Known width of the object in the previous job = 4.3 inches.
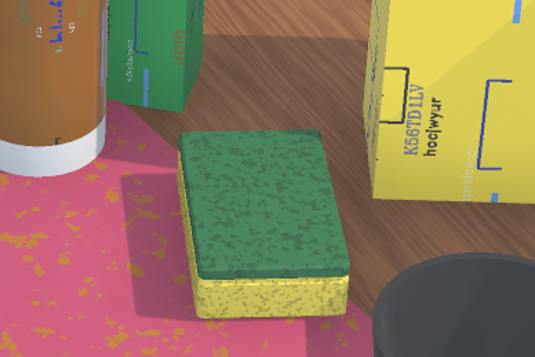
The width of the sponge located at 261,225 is 2.3 inches.
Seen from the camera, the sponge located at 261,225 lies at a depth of 37.5 inches.
